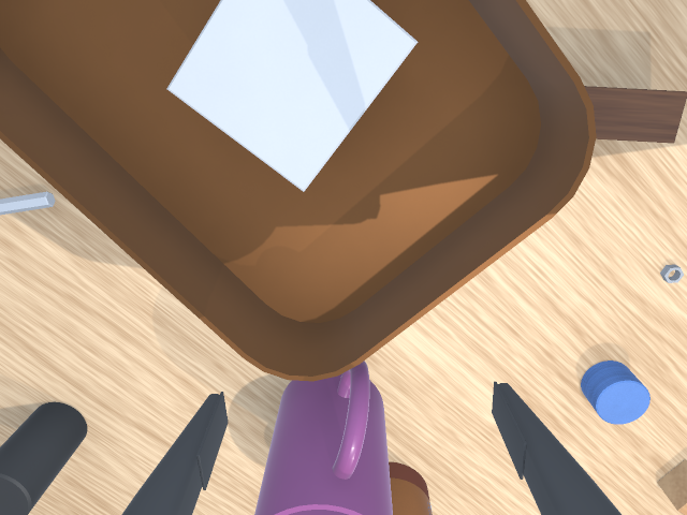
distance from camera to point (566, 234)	289 mm
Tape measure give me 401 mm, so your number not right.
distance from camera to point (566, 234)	401 mm
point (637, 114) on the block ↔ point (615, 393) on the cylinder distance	228 mm
